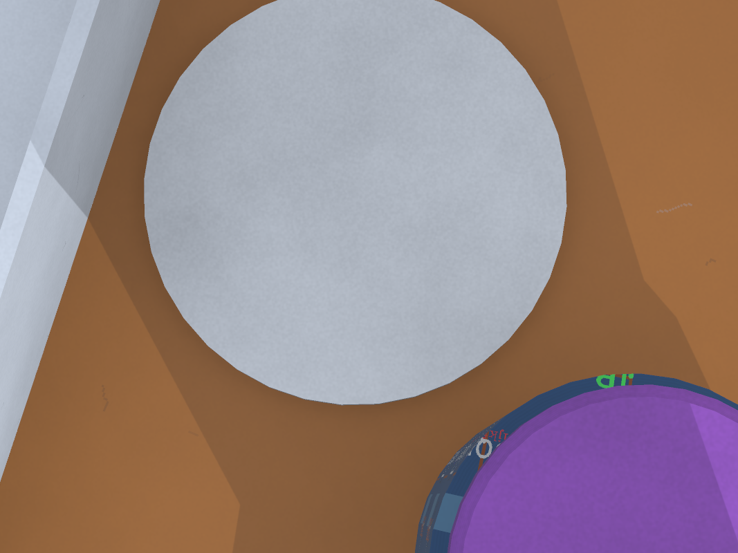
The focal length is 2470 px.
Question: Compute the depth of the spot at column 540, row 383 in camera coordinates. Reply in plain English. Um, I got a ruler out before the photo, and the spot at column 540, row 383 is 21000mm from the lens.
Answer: 21000mm can't be right. It looks like about 539mm.

